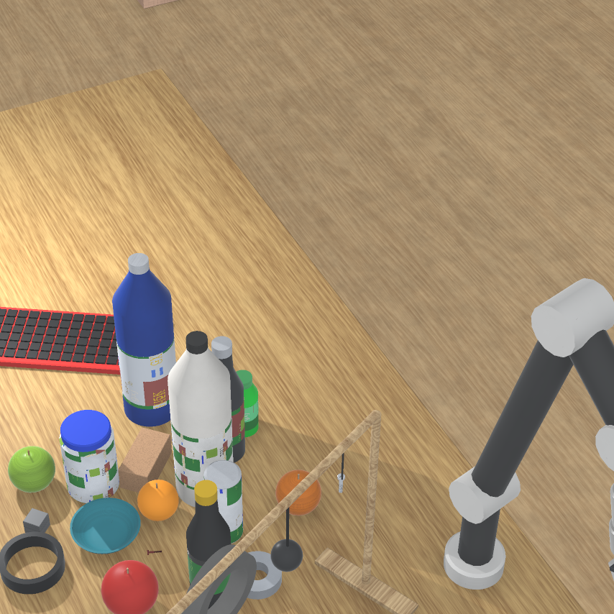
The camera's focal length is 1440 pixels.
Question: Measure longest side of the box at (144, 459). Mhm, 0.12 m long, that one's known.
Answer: 0.12 m

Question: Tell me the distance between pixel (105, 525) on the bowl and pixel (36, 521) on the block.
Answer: 0.12 m

